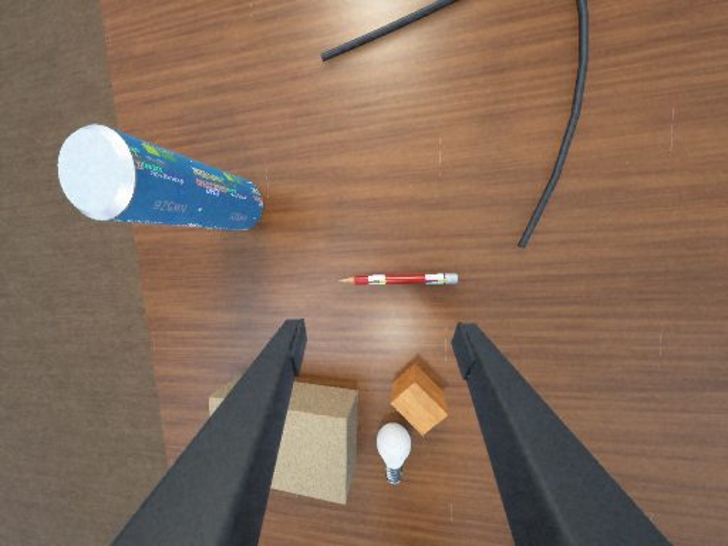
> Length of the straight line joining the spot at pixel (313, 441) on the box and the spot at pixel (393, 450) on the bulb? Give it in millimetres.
That's roughly 73mm.
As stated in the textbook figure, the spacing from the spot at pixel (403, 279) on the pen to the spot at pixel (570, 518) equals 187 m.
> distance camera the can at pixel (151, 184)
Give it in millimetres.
The camera is 154mm from the can at pixel (151, 184).
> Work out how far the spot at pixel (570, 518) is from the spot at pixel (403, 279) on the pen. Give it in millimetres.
About 187mm, going by the photo. Is 187 m a typo?
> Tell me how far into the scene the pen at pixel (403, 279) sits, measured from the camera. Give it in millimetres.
Roughly 244mm.
